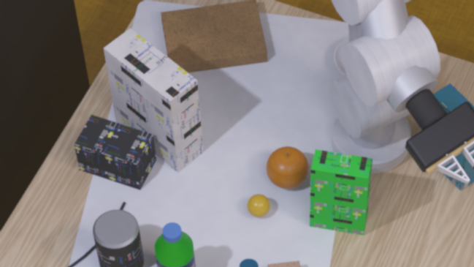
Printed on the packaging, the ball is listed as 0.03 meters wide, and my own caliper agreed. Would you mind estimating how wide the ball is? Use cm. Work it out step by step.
Real size = 3.0 cm (your figure)
So the width is 3.0 cm.
